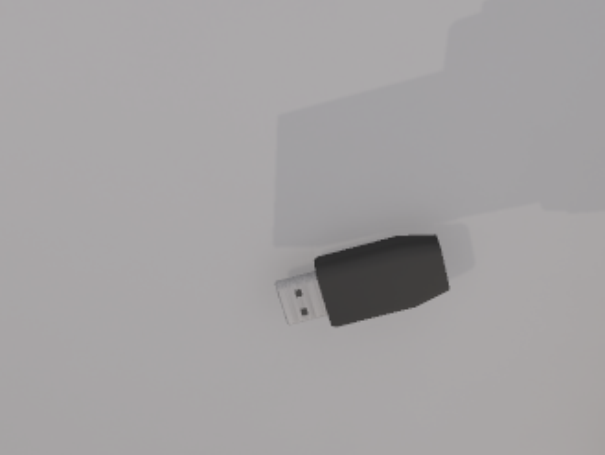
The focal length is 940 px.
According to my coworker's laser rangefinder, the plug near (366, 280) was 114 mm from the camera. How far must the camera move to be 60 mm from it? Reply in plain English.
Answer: That comes to 54 mm.
